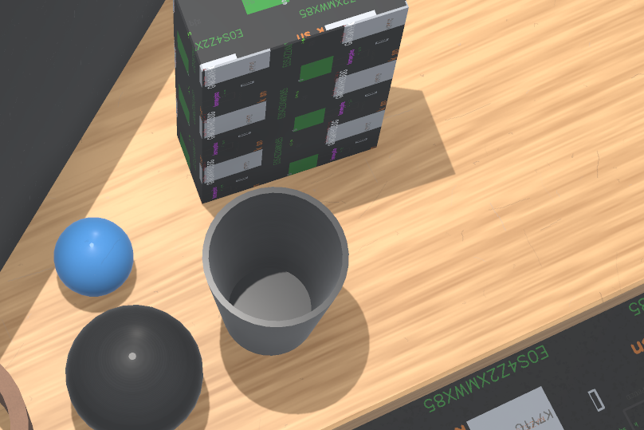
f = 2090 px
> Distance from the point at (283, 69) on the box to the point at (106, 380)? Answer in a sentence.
They're about 17.2 cm apart.
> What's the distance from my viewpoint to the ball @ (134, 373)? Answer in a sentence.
It's 98.3 cm away.
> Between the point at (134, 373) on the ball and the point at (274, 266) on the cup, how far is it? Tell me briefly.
Just about 11.5 cm.
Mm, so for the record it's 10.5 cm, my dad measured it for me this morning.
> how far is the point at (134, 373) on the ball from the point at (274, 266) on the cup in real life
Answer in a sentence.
It's 10.5 cm, as stated.
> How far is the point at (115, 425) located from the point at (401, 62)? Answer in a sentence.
It comes to 23.5 cm.
